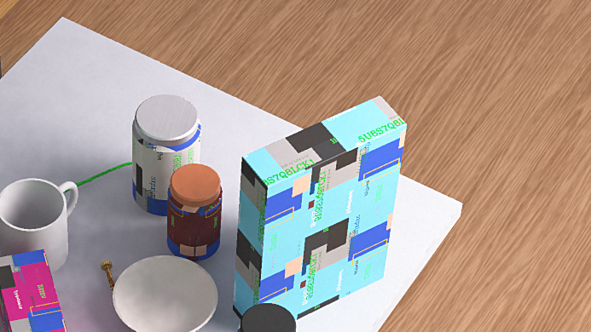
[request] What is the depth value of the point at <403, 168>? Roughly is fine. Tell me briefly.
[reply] The point at <403, 168> sits about 3.6 meters away.
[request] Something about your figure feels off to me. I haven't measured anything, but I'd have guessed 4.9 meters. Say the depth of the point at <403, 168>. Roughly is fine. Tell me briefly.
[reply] 3.6 meters from the camera.
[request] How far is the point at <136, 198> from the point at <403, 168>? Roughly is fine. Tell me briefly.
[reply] About 1.2 meters.
